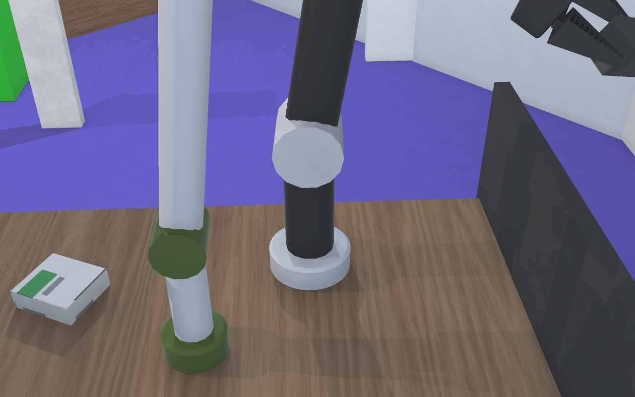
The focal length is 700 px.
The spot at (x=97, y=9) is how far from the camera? about 338.4 cm
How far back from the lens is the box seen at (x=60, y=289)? about 80.5 cm
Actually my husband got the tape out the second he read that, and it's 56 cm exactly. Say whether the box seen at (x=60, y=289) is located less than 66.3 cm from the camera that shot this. yes
